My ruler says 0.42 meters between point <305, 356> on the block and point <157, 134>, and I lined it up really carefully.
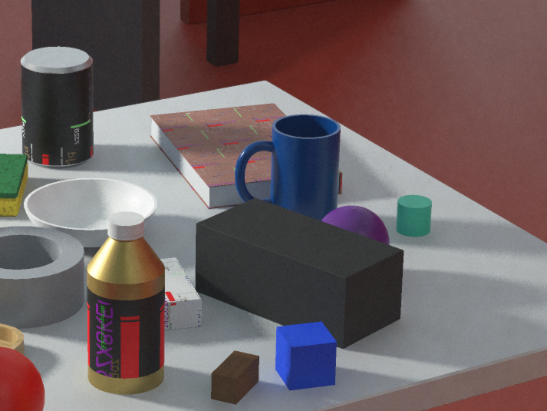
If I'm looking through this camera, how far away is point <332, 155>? 1.58 meters
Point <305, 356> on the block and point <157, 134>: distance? 0.42 meters
